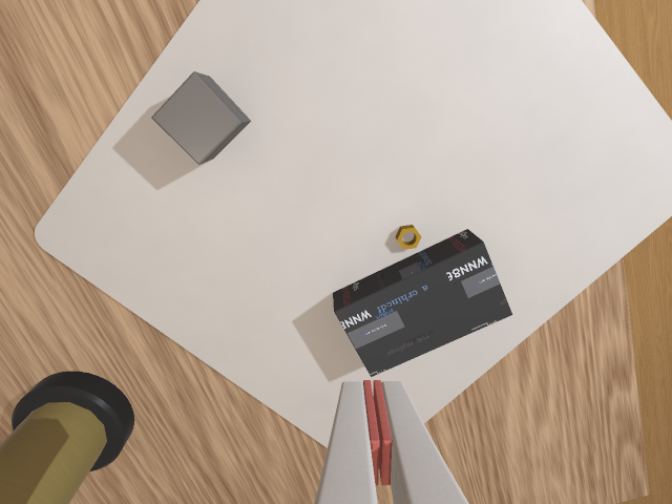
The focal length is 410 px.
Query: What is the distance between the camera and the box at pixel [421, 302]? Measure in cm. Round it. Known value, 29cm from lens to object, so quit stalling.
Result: 29cm
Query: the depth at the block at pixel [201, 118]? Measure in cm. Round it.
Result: About 24cm
